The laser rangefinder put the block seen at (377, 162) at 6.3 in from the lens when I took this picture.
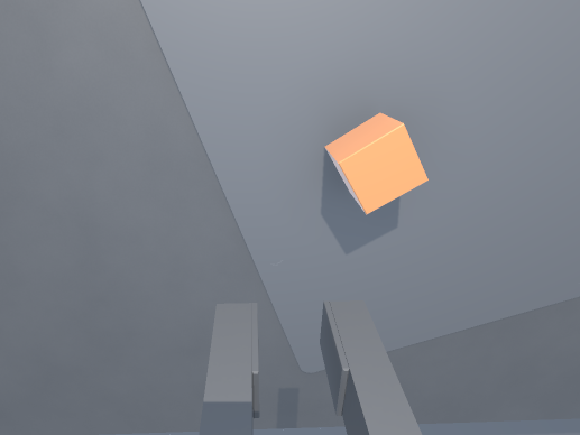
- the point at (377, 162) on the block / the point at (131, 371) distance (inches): 8.4
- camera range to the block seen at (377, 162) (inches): 6.3
